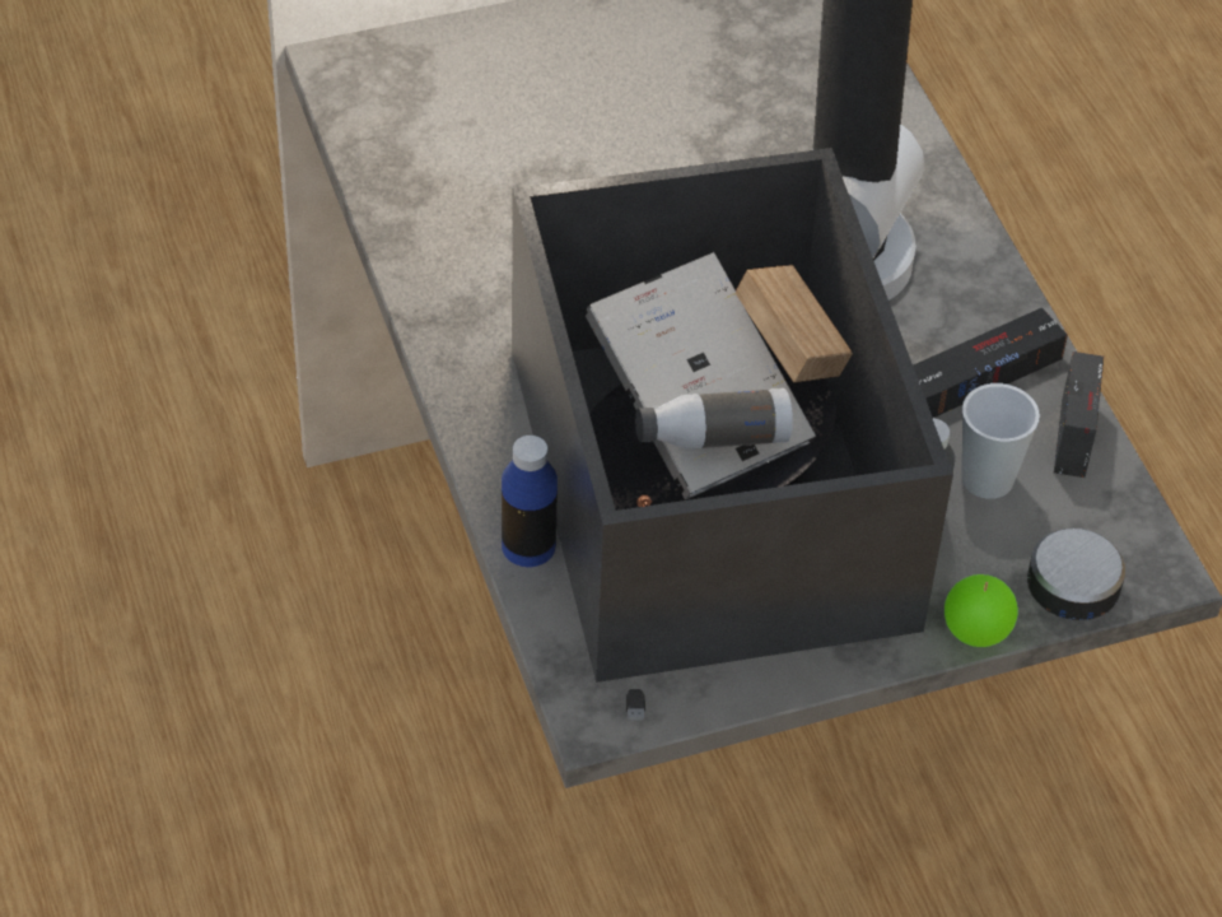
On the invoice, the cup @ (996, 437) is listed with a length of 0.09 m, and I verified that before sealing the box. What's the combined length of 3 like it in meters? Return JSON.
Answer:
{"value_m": 0.27}
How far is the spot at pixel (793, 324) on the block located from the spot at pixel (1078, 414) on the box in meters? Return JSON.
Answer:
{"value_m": 0.25}
